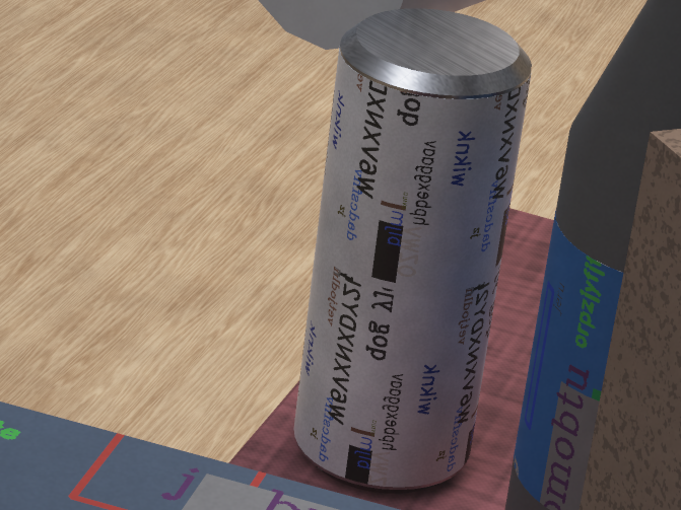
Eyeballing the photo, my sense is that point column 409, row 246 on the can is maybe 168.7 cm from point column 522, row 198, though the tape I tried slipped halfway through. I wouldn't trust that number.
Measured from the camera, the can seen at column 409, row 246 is 67.4 cm away.
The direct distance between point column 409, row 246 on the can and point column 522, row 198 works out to 159.8 cm.
